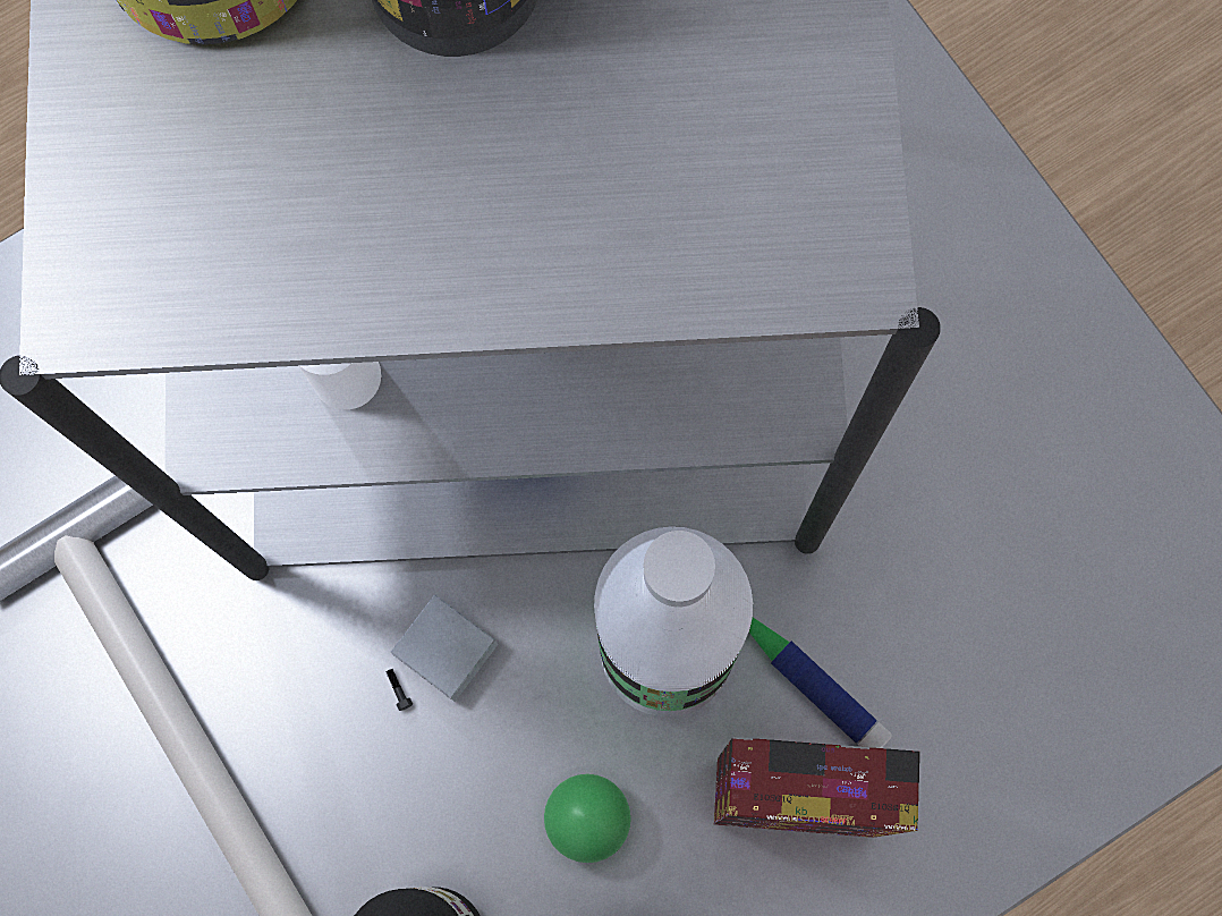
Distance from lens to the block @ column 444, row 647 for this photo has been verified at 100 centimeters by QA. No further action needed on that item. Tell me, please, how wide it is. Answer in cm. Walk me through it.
Distance from the camera ≈ 100.0 cm (from the question)
Endpoints: (413, 624), (476, 672)
Size in the image = √((476 - 413)² + (672 - 624)²) = 79 px
Focal length ≈ 1840 px
True size = distance from the camera · size in the image / focal length = 100.0 · 79 / 1840 = 4.3 cm
